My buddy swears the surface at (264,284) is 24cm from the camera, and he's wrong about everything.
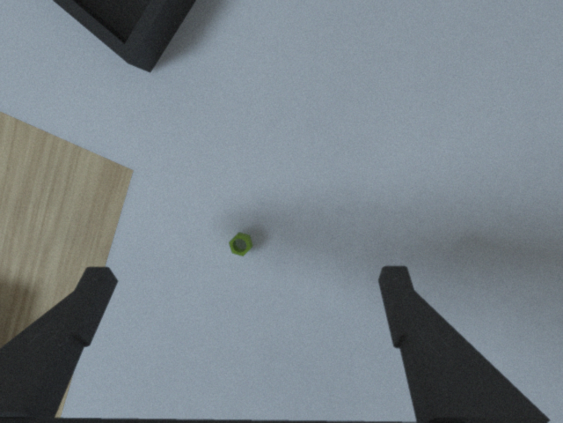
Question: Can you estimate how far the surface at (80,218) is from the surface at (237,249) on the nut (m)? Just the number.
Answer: 0.084

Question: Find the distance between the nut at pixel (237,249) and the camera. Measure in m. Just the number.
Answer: 0.155

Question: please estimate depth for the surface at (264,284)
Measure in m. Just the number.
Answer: 0.16

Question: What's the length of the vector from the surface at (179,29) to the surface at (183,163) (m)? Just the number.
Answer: 0.058

